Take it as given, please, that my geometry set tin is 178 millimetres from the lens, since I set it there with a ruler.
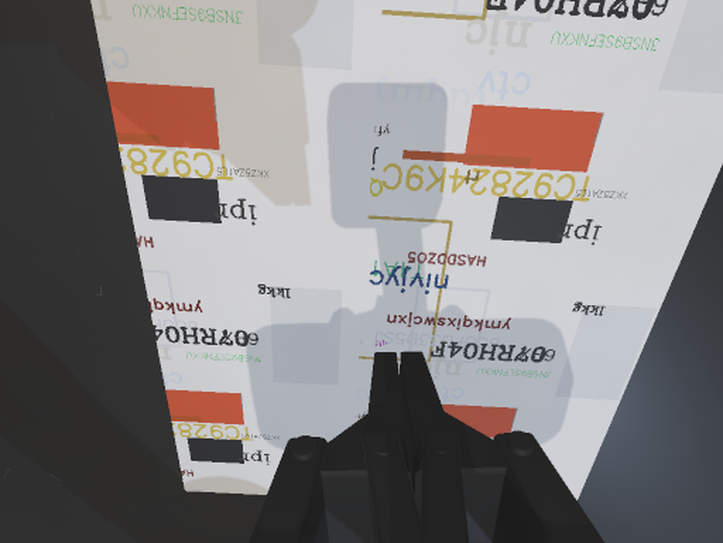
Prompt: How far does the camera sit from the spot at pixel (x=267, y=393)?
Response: 187 millimetres

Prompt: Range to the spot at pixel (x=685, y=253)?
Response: 155 millimetres

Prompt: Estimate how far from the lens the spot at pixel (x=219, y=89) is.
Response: 132 millimetres

